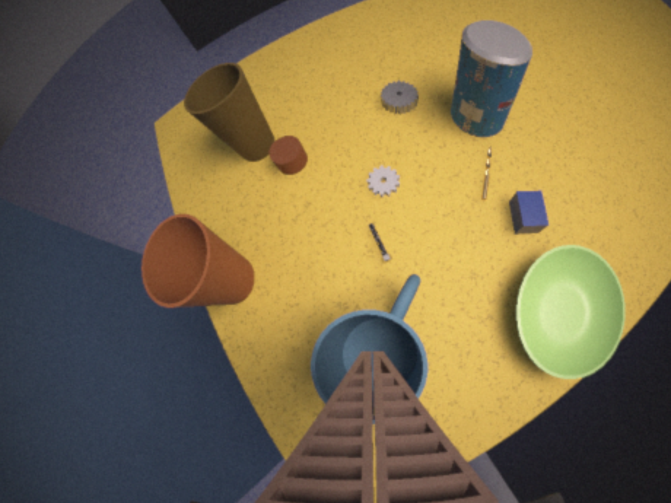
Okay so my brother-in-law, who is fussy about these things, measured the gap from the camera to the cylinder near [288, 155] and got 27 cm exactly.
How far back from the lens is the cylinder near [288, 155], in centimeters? 27
